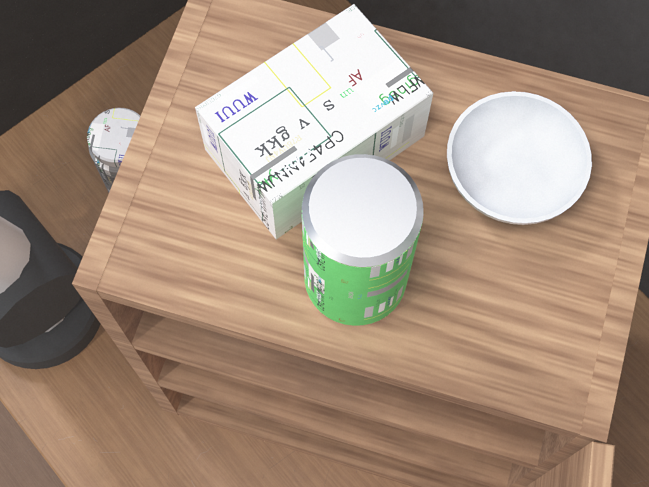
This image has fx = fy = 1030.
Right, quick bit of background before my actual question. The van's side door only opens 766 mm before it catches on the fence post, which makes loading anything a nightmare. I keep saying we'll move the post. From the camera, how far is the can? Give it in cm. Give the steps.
True size ≈ 6.3 cm
Edge pixels: (303, 240), (417, 240)
Size in the image = 417 - 303 = 114 px
Depth = focal length · true size / size in the image = 1030 · 6.3 / 114 = 56.9 cm
